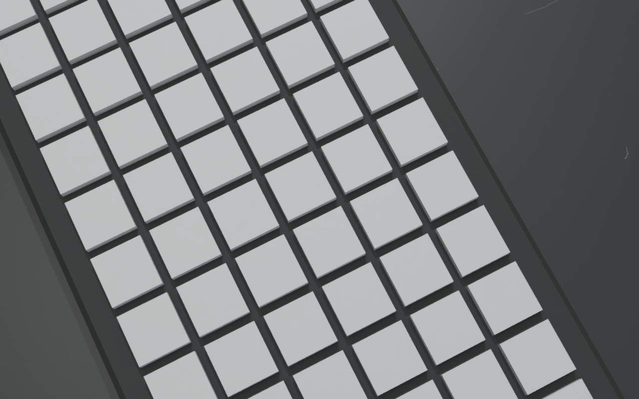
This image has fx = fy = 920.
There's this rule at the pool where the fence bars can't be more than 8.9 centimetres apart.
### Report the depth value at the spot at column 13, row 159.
28.1 centimetres

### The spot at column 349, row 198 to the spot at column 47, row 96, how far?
9.8 centimetres

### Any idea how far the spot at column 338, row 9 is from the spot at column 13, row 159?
11.1 centimetres

